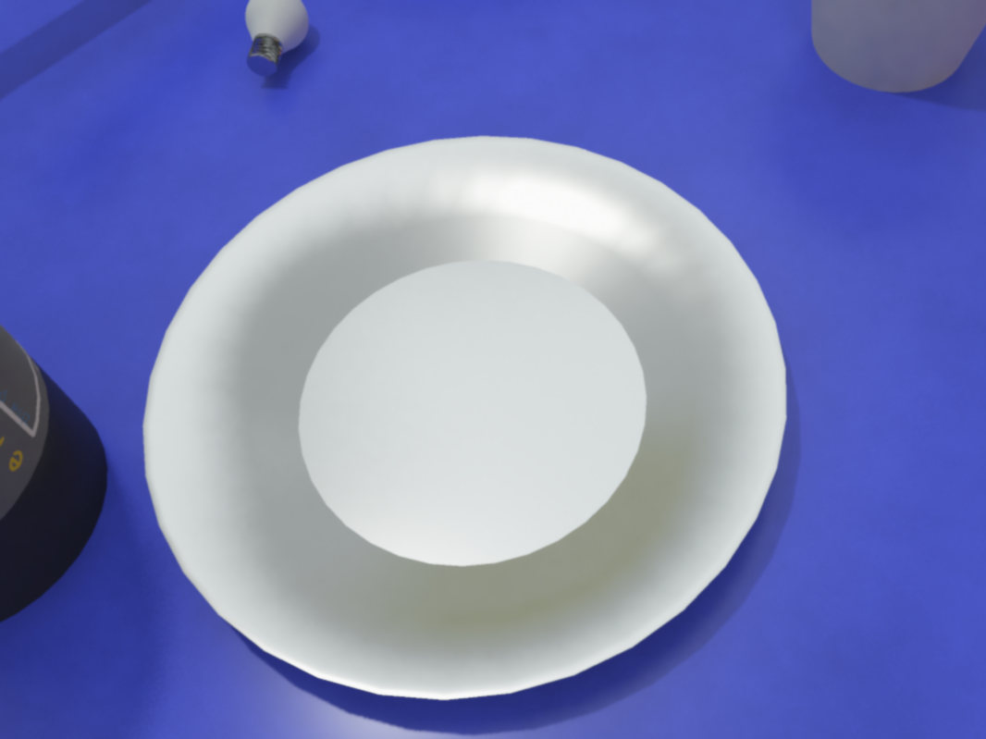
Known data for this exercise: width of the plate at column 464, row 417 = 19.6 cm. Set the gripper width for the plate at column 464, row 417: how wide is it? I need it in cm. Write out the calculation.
Real span ≈ 19.6 cm (given)
There's nothing to calculate: the width is 19.6 cm.
